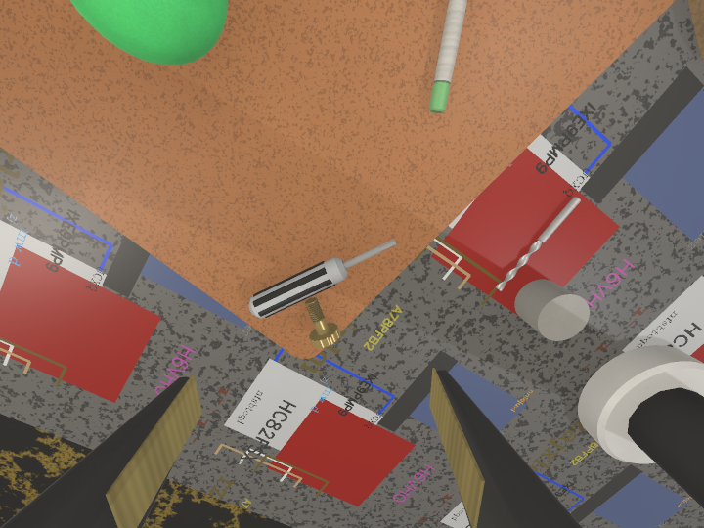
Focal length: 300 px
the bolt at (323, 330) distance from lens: 18.2 cm
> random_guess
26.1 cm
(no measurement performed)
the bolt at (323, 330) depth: 18.2 cm
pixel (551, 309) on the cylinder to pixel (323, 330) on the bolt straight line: 13.4 cm
